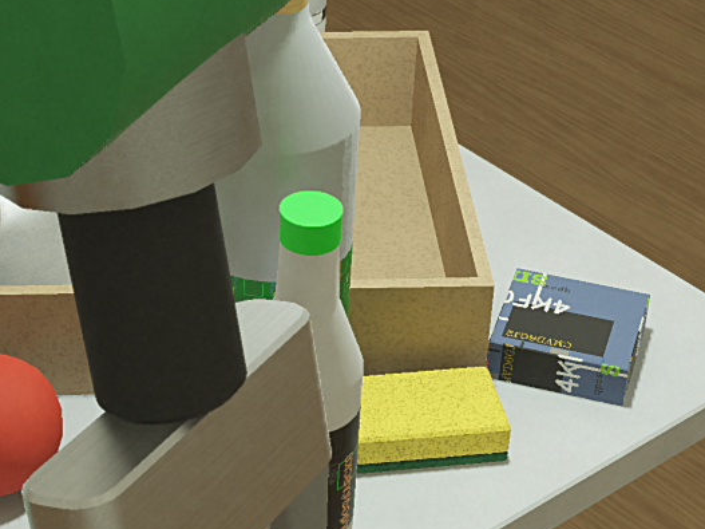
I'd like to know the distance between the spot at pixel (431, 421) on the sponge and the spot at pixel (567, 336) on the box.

Approximately 11.7 cm

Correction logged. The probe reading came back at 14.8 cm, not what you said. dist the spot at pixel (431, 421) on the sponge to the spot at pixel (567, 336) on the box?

14.8 cm

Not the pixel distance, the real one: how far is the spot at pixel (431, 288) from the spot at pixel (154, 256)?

Approximately 81 cm

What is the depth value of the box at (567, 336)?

Approximately 163.7 cm

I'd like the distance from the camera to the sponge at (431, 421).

Approximately 155.2 cm

